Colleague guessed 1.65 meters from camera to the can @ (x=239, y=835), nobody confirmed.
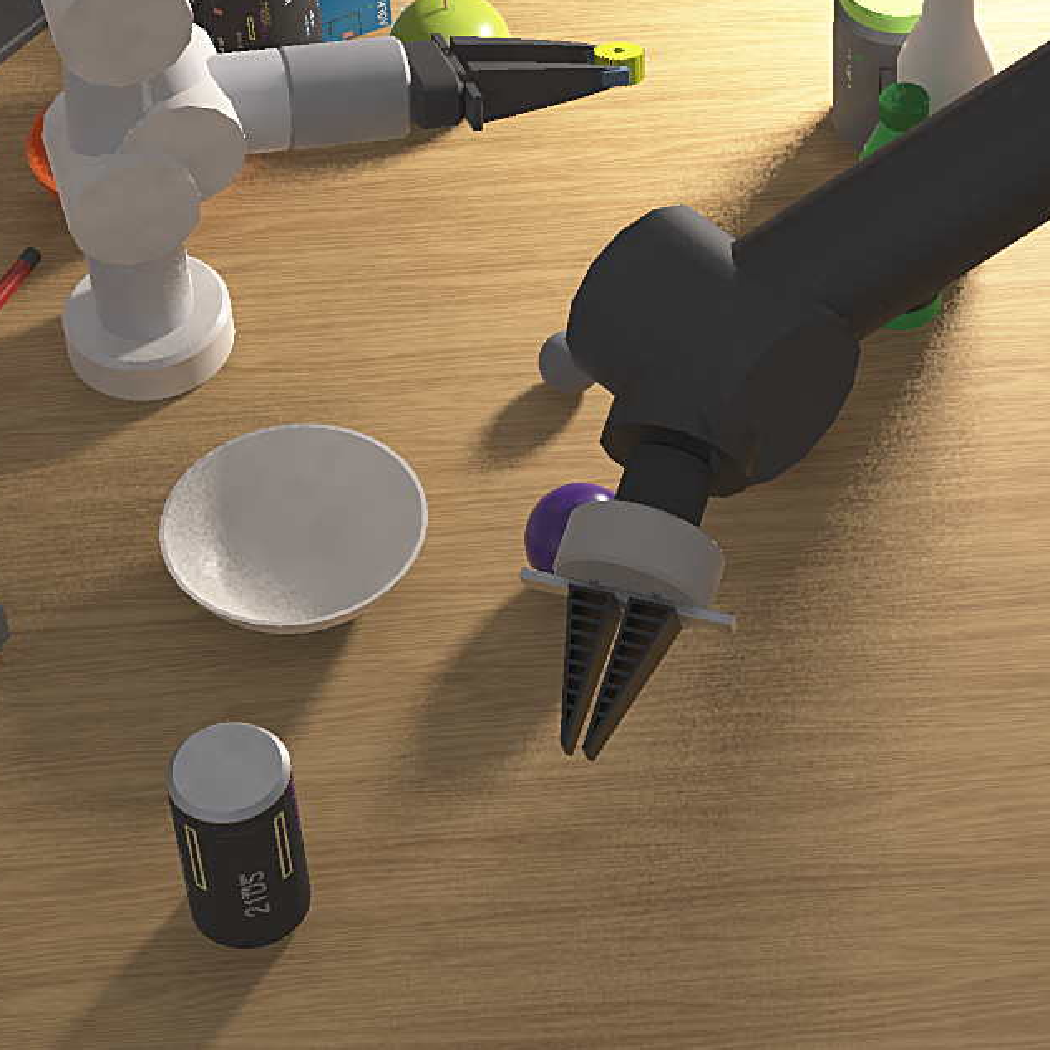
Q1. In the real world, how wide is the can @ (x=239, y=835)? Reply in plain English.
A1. The physical width of the can @ (x=239, y=835) comes out to 0.06 meters.

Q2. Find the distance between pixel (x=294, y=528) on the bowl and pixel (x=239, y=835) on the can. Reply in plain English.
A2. Measured point to point, pixel (x=294, y=528) on the bowl and pixel (x=239, y=835) on the can are 0.32 meters apart.

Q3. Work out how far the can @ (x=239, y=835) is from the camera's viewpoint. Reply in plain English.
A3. The range from the camera to the can @ (x=239, y=835) is 1.95 meters.

